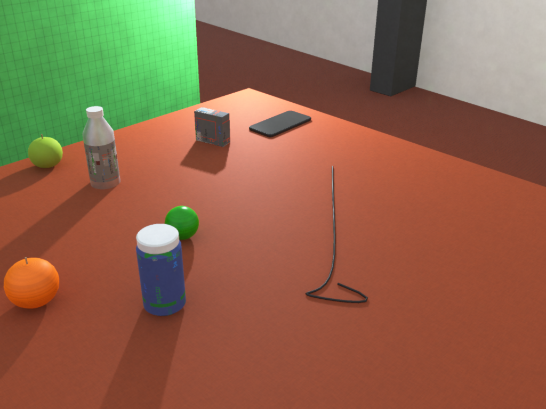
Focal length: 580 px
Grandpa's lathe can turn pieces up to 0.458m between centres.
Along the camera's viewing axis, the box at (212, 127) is 1.308m out.
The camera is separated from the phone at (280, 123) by 1.421m.
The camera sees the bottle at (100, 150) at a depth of 1.101m.
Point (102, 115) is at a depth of 1.09m.
